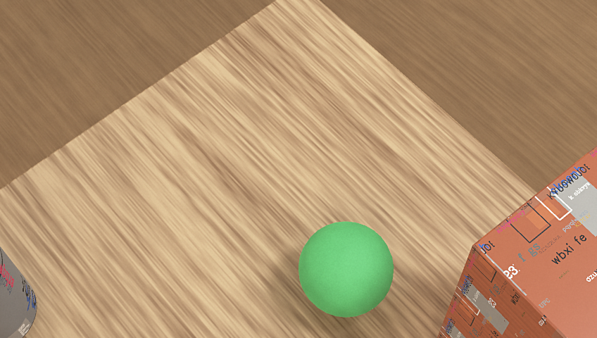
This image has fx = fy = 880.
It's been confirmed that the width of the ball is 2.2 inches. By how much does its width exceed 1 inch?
1.2 inches.

